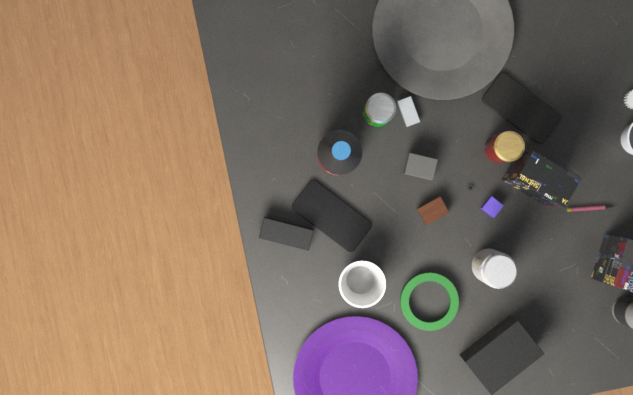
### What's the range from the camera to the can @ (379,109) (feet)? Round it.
7 ft

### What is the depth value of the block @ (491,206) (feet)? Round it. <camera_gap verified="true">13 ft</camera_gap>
13 ft

